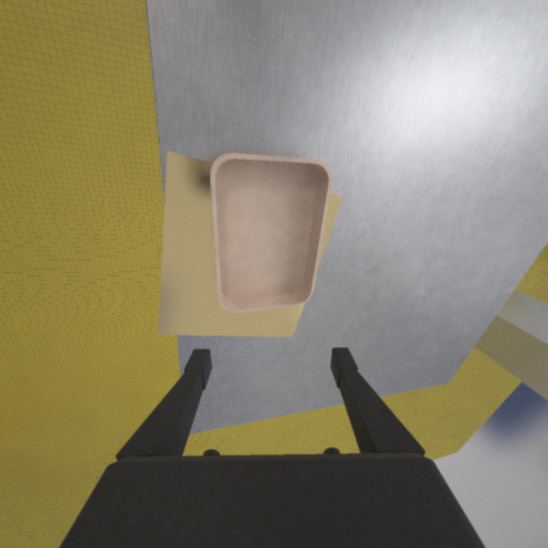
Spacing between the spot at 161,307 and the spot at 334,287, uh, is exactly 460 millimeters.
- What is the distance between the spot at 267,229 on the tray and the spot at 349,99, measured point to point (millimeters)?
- 298 millimeters.
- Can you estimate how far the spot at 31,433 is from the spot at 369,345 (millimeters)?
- 3007 millimeters.
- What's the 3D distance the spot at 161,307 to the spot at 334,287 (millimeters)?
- 460 millimeters.
